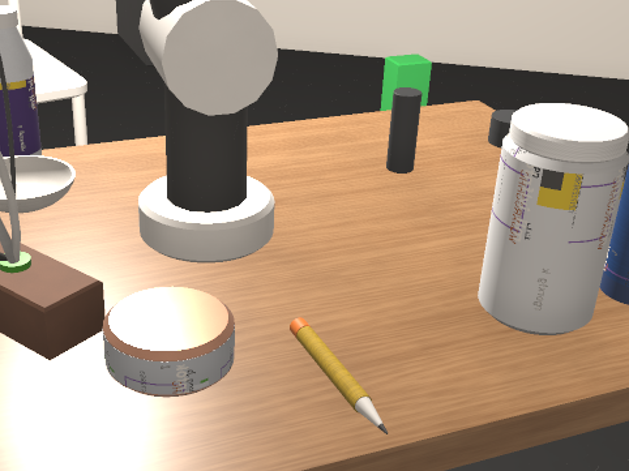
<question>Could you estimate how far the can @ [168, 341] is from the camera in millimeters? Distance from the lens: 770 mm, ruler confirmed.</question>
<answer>770 mm</answer>
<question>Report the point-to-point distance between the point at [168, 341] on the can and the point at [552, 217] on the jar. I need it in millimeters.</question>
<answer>approximately 356 mm</answer>
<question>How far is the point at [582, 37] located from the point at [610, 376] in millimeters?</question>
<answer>approximately 4562 mm</answer>
